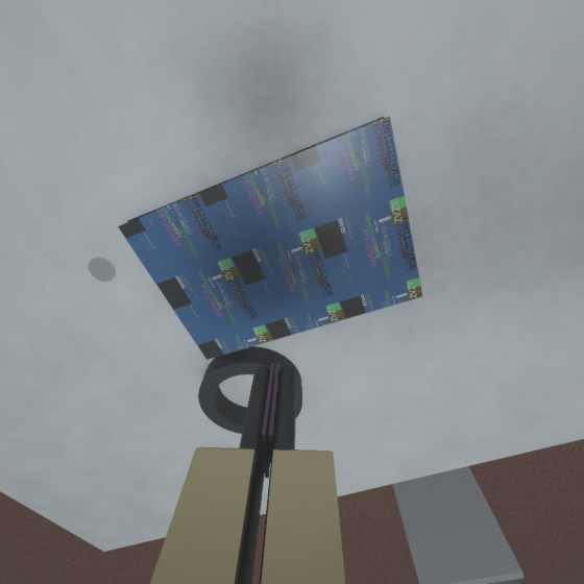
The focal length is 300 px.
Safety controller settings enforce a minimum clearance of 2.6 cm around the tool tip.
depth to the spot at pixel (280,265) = 23.7 cm
